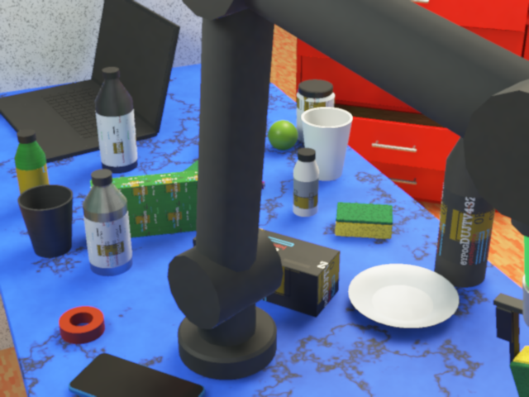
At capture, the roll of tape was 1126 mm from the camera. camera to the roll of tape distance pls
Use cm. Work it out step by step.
Distance = 112.6 cm (from the question)
Answer: 112.6 cm
